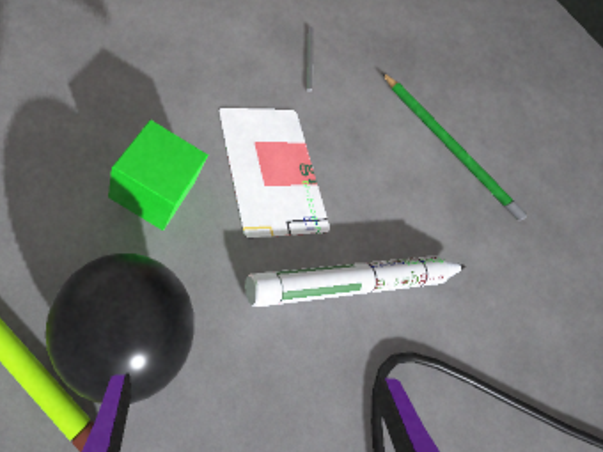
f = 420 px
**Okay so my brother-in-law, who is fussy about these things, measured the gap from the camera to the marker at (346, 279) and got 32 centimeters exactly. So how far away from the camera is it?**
32 centimeters

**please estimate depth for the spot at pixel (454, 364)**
36.3 centimeters

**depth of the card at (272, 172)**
35.2 centimeters

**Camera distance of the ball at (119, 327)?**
18.5 centimeters

